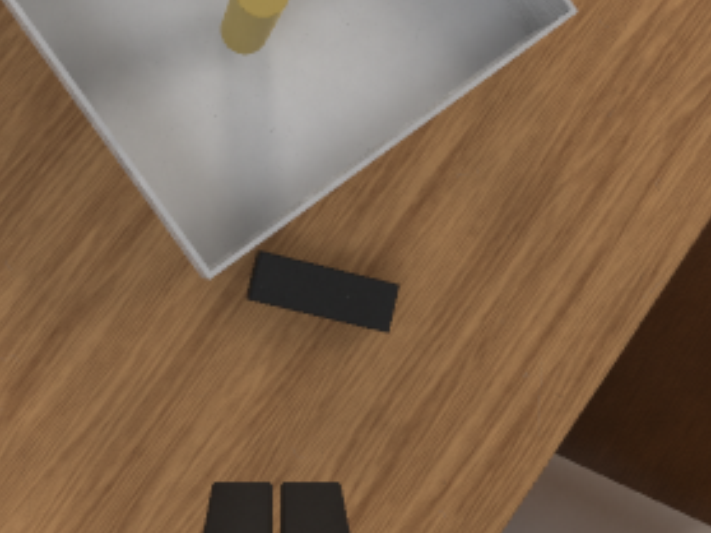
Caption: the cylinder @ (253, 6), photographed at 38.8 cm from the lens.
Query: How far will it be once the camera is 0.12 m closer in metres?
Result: 0.268
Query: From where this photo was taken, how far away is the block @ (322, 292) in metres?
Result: 0.456
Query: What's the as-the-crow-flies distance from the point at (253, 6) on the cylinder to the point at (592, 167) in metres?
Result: 0.225
